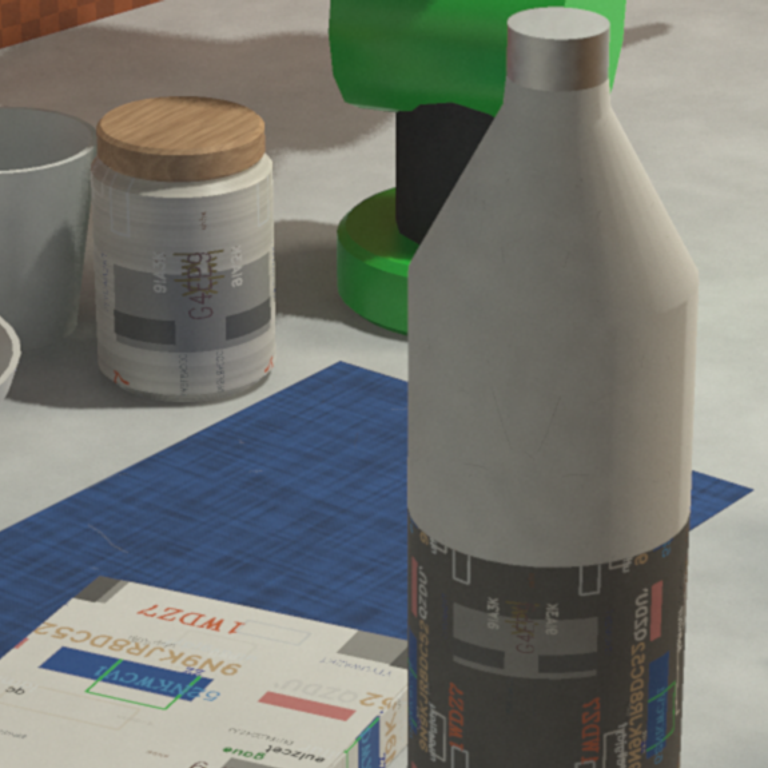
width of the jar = 7.7 cm.
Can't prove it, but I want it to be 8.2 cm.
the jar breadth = 7.7 cm.
